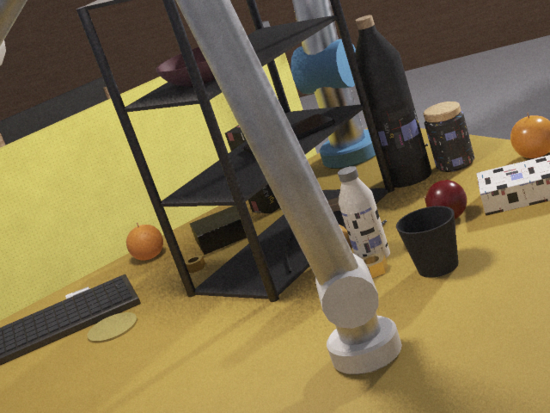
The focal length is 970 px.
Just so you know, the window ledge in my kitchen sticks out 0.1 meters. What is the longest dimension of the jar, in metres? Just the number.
0.12

